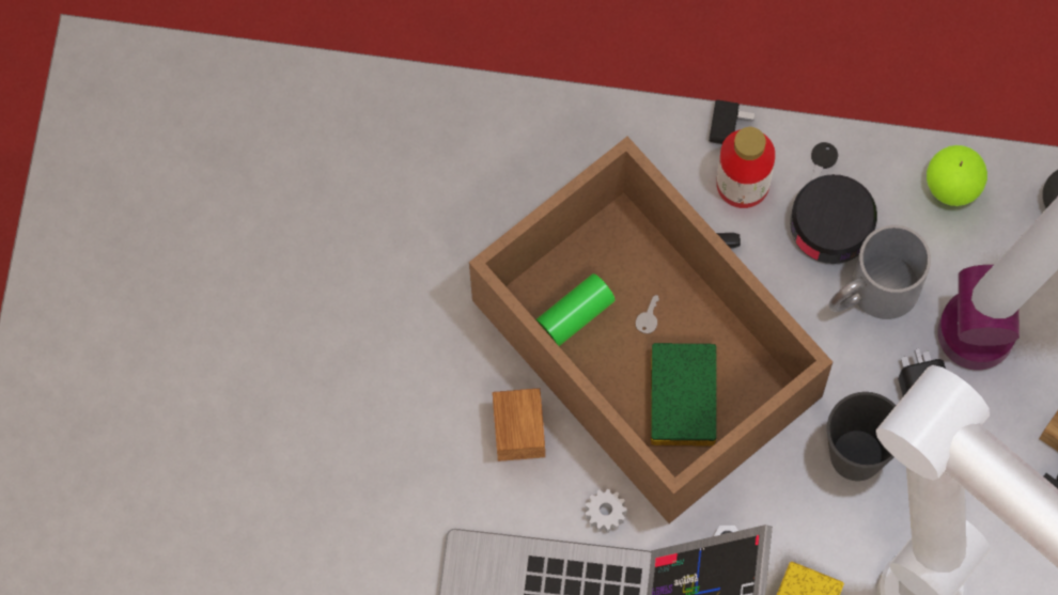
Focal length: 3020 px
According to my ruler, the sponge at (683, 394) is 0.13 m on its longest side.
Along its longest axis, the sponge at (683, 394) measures 0.13 m.
